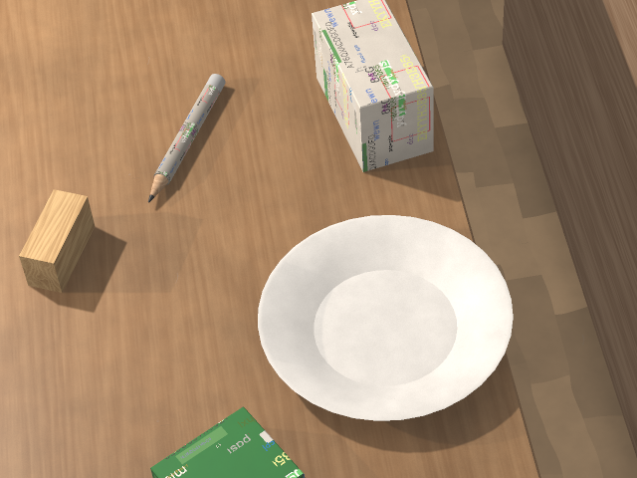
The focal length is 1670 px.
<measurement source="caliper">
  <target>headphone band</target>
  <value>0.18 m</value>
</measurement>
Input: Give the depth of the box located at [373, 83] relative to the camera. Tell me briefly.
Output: Somewhere near 1.31 m.
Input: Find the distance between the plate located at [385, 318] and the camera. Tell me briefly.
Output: 1.26 m or so.
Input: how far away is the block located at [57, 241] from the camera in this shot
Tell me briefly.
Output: Approximately 1.28 m.
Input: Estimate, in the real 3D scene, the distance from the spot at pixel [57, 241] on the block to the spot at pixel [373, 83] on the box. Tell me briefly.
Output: Straight line: 0.27 m.
